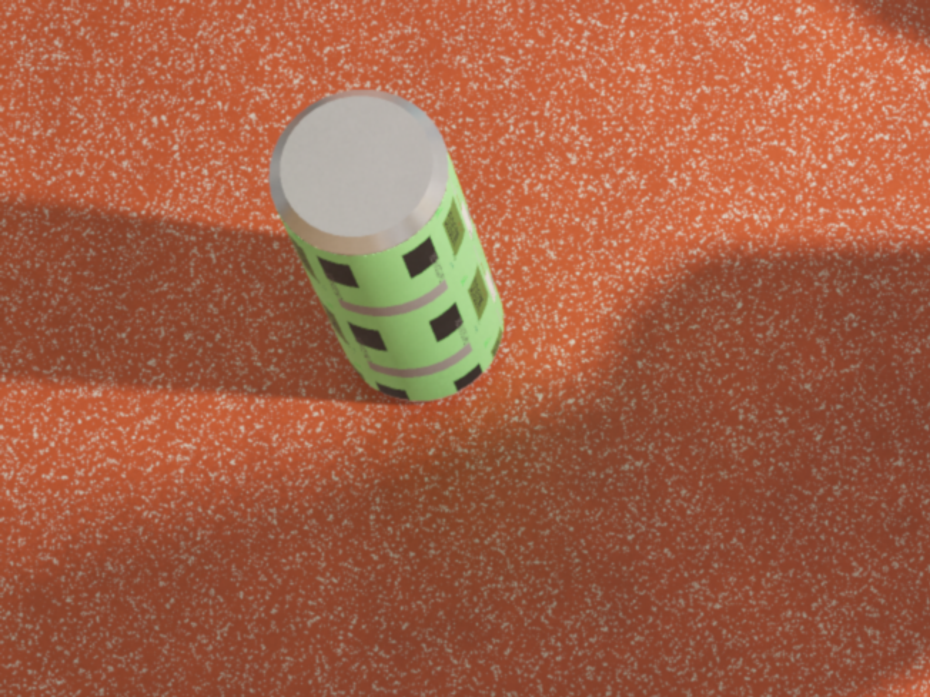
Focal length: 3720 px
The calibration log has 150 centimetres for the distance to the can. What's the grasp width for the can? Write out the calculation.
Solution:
Depth = 150.0 cm (given)
Edge pixels: (309, 275), (470, 216)
Size in the image = √((470 − 309)² + (275 − 216)²) = 171 px
Physical size = depth × size in the image ÷ focal length = 150.0 × 171 ÷ 3720 = 6.9 cm
